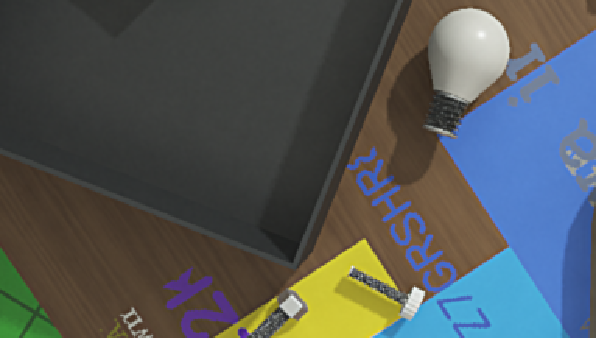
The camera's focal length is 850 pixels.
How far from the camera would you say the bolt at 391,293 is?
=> 0.378 meters from the camera.
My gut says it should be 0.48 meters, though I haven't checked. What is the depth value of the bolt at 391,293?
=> Roughly 0.378 meters.
